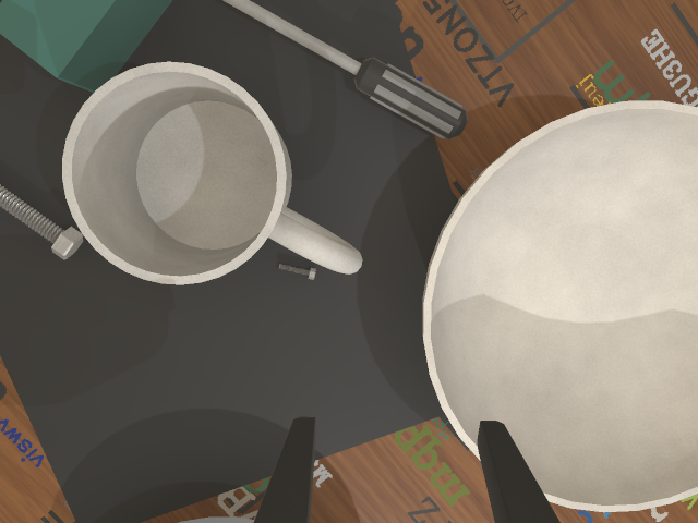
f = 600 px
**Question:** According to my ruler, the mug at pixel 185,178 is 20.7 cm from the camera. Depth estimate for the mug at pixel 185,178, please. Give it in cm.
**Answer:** 20.7 centimeters

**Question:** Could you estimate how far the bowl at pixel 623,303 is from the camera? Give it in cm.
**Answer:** ~22.4 centimeters

